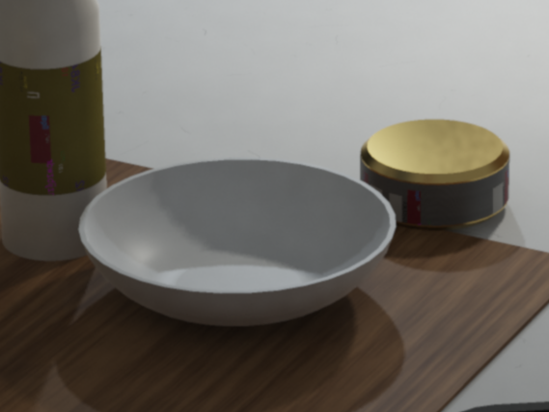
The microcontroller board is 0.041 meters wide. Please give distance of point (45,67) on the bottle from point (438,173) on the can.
0.23 meters.

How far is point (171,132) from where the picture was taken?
1.85 meters.

